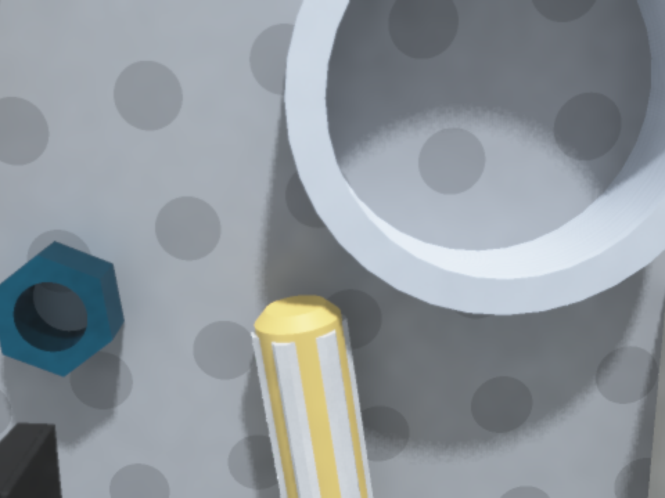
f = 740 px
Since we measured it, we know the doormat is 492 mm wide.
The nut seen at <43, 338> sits 172 mm from the camera.
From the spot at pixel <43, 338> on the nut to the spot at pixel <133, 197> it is 40 mm.
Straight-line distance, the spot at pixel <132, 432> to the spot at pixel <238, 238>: 58 mm.
